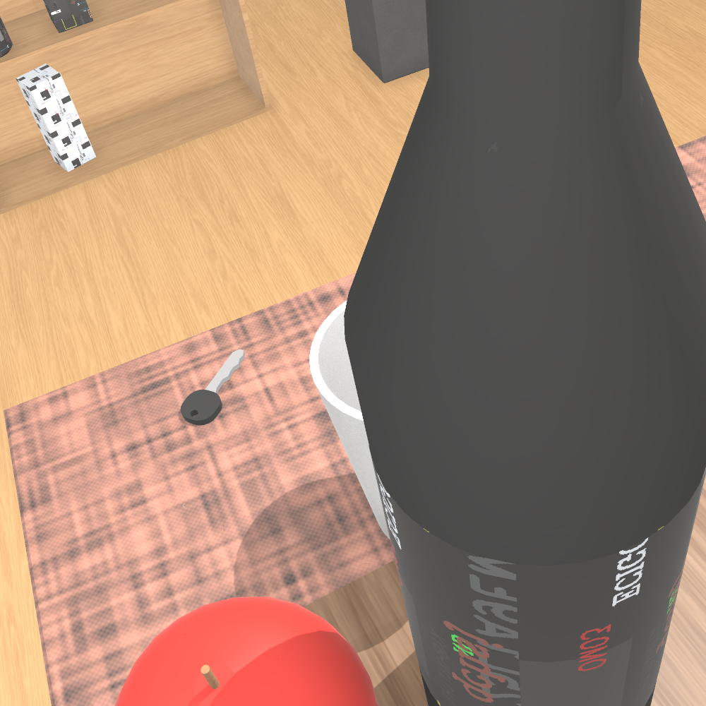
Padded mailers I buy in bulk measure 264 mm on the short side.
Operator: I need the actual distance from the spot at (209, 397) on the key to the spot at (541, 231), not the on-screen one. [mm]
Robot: ~305 mm
